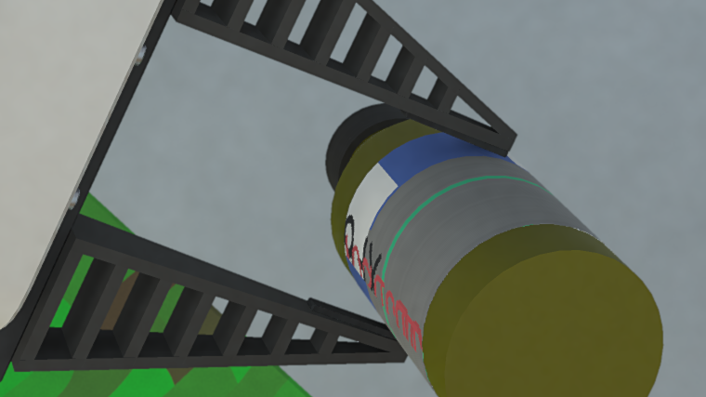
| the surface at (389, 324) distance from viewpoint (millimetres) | 451 |
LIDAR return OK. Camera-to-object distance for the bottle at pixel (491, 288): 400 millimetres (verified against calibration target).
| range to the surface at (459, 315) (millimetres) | 401 |
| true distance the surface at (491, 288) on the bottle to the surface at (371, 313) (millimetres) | 1183 |
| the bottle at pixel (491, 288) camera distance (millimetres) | 400 |
